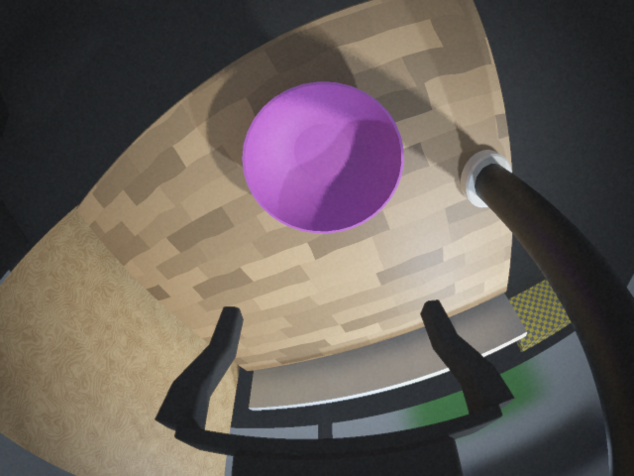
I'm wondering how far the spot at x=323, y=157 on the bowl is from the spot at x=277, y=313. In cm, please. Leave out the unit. 33
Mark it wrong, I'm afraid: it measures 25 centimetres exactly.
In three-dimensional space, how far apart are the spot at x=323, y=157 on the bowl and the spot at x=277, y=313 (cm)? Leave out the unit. 25
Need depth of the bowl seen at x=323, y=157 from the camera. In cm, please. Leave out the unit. 24
